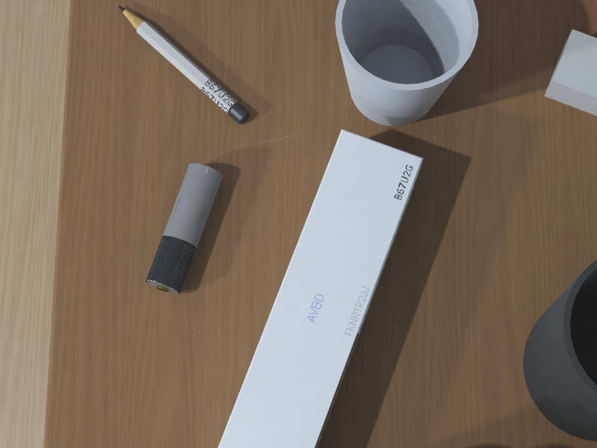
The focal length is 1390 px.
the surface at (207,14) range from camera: 74.4 cm
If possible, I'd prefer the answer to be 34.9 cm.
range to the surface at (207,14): 74.4 cm
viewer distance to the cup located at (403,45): 73.6 cm
